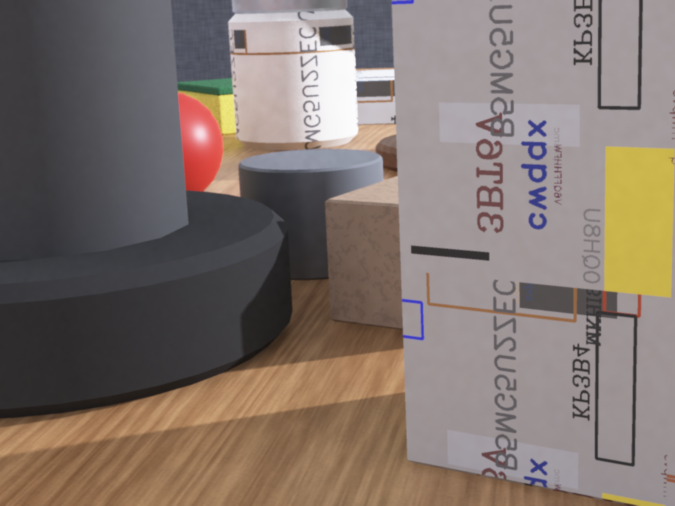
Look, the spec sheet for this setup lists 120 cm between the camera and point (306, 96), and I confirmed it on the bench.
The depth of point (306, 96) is 120 cm.
